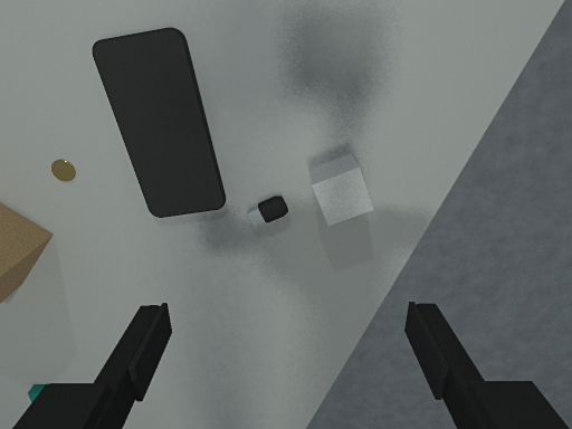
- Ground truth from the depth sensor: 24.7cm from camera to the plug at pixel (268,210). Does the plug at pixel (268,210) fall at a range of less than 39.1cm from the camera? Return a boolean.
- true
